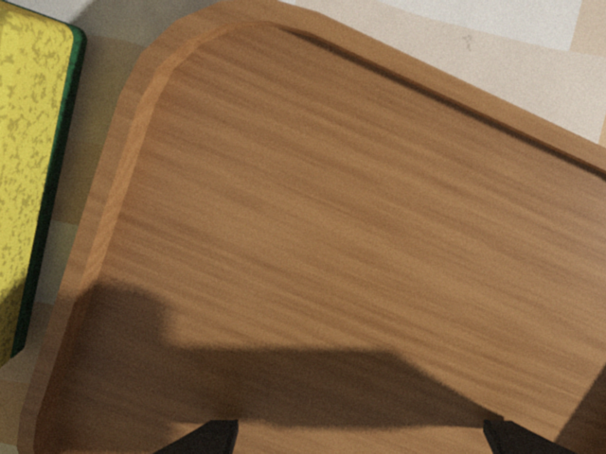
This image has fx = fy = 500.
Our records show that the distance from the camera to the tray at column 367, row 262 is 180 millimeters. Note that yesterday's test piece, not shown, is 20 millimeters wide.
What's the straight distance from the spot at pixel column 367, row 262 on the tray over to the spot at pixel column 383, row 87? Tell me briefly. 62 millimeters
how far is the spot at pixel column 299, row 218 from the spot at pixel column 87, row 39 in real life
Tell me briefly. 93 millimeters
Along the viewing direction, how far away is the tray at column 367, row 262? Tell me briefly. Based on your figure, 180 millimeters.
